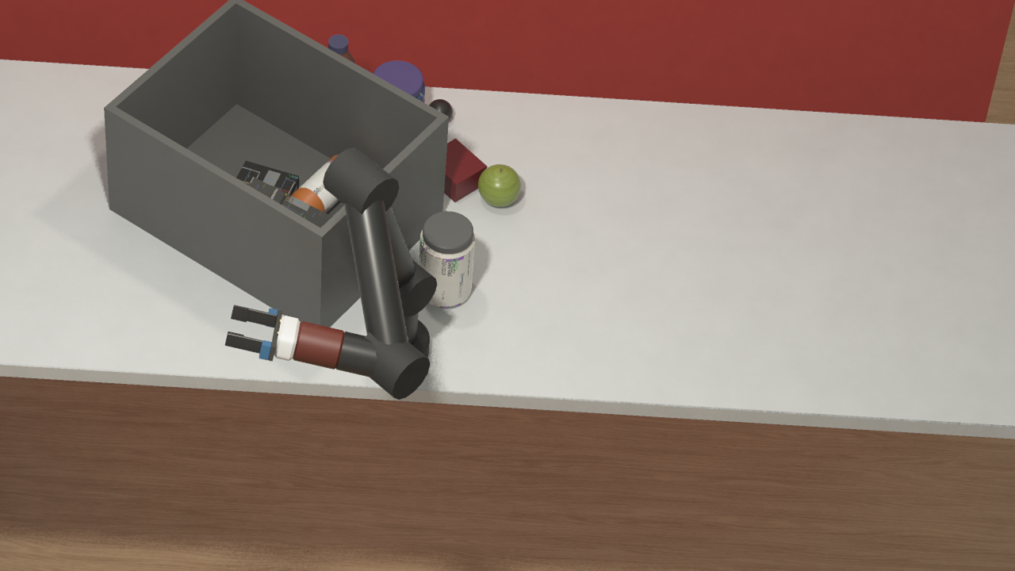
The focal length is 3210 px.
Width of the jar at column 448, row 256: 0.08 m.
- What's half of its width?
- Going by the figure you gave, it's 0.04 m.
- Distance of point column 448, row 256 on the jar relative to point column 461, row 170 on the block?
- Straight line: 0.26 m.
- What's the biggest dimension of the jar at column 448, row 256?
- 0.15 m.
